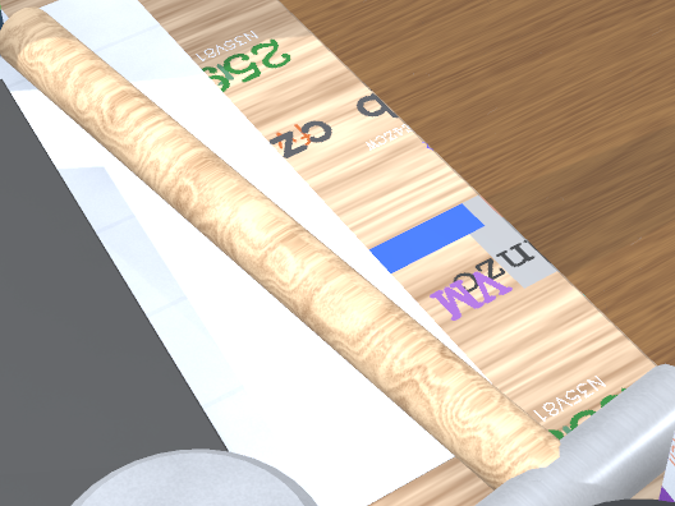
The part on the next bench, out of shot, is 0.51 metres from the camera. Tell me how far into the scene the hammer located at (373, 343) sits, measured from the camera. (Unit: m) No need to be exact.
It's roughly 0.53 metres from the lens.
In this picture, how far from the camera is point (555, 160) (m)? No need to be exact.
Close to 1.55 metres.
